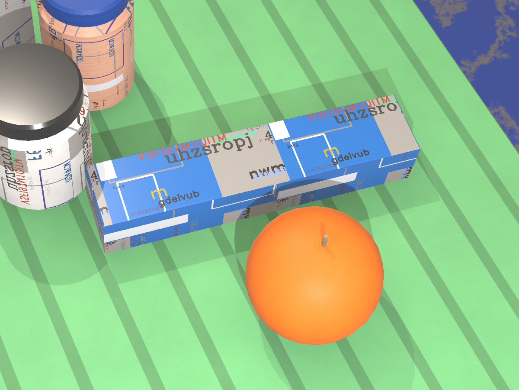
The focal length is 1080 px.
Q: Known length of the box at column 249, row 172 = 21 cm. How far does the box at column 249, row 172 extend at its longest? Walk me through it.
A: True size = 21.0 cm (given)
So the length is 21.0 cm.
